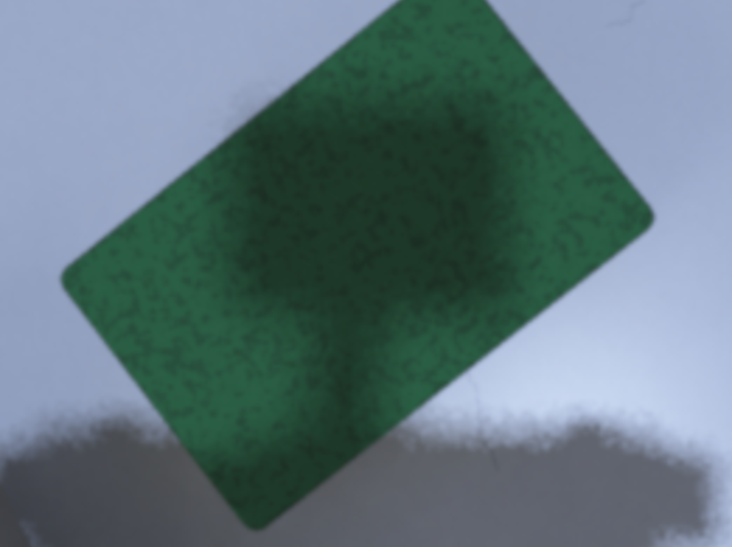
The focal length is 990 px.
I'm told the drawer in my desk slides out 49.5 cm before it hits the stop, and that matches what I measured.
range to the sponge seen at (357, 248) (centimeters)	20.8
